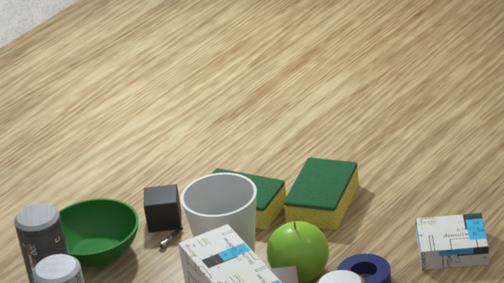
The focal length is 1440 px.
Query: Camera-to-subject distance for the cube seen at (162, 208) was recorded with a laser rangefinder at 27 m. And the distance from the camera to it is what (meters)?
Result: It looks closer to 1.83 m, so I'd double-check that 27 m.
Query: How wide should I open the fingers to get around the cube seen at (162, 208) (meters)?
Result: 0.05 m
